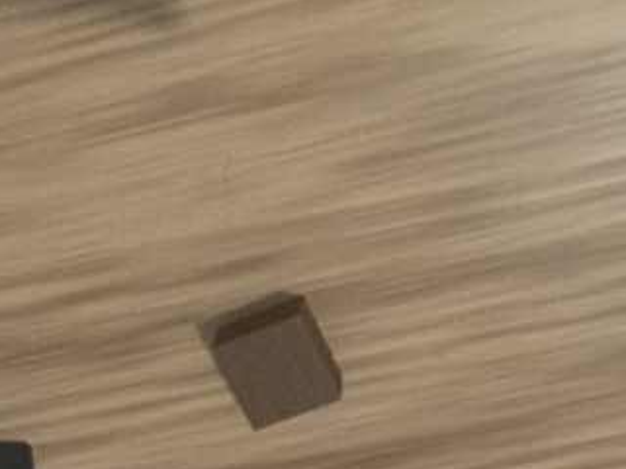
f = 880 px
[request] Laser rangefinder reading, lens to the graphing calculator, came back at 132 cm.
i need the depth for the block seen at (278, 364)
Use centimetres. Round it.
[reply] 28
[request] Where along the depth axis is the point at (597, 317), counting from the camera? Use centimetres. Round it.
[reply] 29
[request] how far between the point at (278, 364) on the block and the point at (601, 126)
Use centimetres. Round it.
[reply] 13
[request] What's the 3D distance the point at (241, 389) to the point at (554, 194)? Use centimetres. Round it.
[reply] 12
